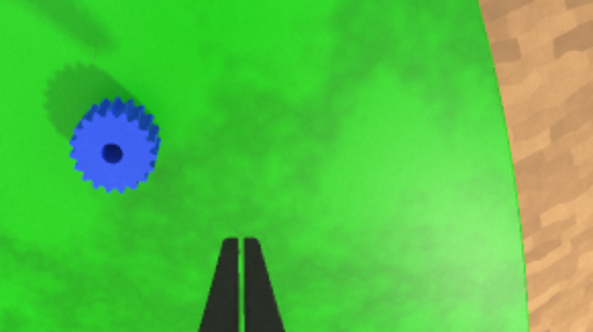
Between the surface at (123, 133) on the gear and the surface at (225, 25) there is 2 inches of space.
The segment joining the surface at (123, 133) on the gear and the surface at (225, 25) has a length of 2 inches.
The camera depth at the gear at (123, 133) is 6 inches.
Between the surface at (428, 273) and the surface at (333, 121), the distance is 4 inches.
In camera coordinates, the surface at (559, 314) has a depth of 60 inches.
